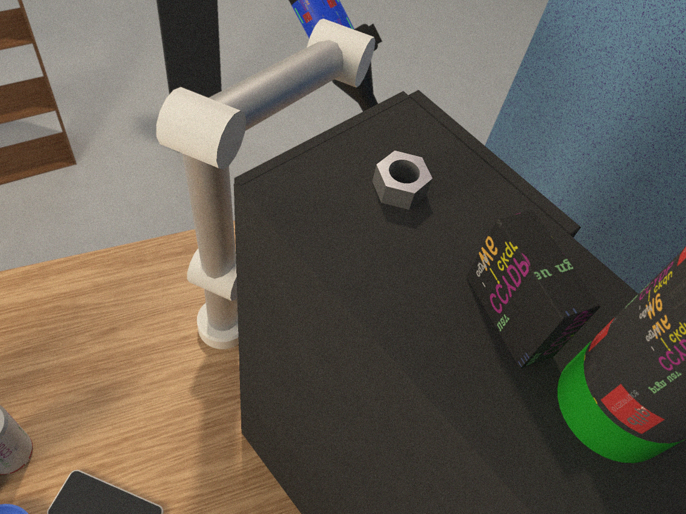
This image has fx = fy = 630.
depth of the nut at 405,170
50.3 centimetres
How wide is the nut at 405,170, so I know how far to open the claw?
4.3 centimetres
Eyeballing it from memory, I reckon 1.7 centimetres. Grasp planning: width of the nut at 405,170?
4.3 centimetres
